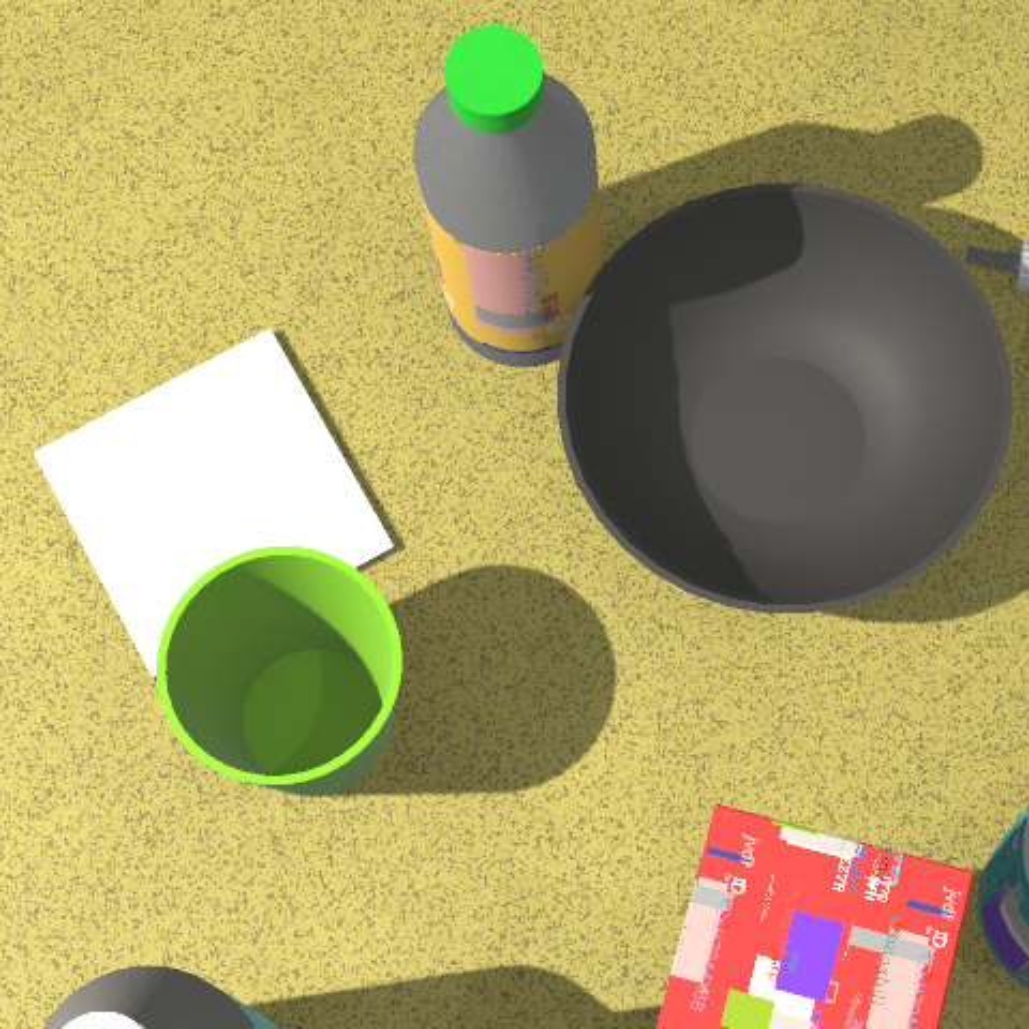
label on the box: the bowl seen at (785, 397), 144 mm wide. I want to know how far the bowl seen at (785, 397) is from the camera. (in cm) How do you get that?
Physical span = 14.4 cm, as given
Edges: (558, 398), (1010, 398)
Span in the image = 1010 − 558 = 452 px
Focal length ≈ 2510 px
Distance = focal length × physical span / span in the image = 2510 × 14.4 / 452 = 80.0 cm
